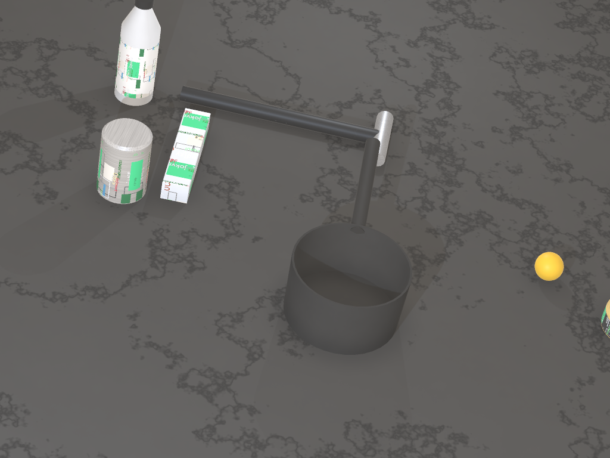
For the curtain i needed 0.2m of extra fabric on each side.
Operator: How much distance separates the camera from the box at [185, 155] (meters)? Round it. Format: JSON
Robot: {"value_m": 2.6}
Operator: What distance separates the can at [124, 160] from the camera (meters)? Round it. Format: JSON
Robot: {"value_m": 2.5}
